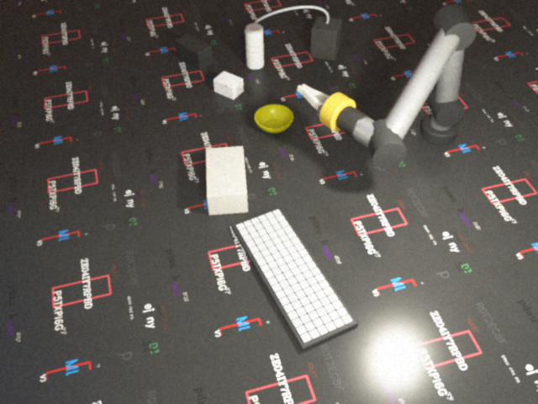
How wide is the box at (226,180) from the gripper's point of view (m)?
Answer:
0.09
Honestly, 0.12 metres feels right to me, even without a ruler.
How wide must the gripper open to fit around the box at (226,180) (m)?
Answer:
0.09
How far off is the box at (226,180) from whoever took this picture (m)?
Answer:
1.41
